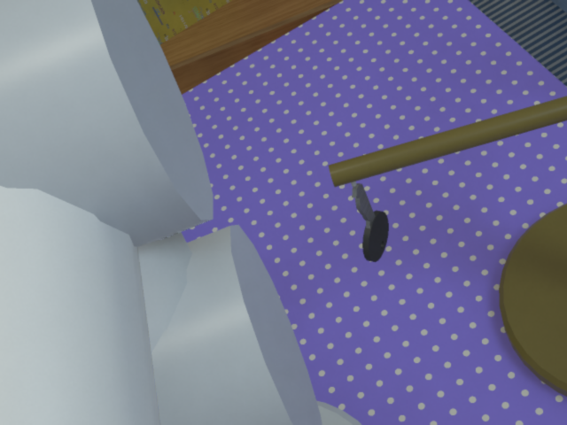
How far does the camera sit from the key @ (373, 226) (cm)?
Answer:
42 cm
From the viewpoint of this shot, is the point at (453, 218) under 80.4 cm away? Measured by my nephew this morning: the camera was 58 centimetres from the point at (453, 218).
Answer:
Yes
